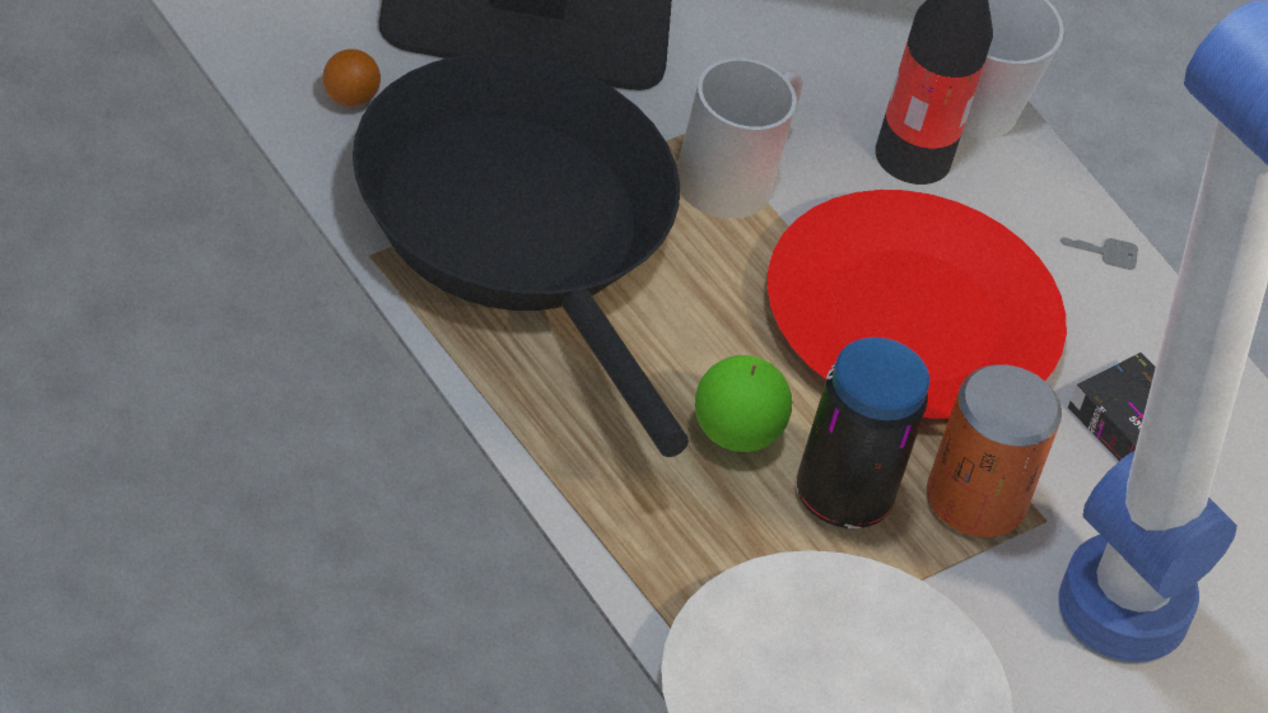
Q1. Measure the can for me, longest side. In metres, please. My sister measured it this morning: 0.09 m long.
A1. 0.09 m.

